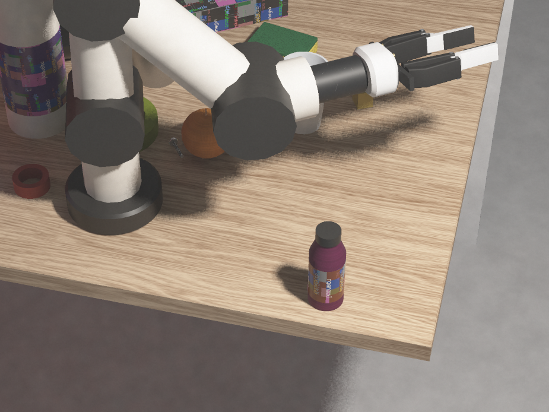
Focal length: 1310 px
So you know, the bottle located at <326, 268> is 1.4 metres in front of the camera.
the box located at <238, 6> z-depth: 1.8 metres
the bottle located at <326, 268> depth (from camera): 1.4 metres
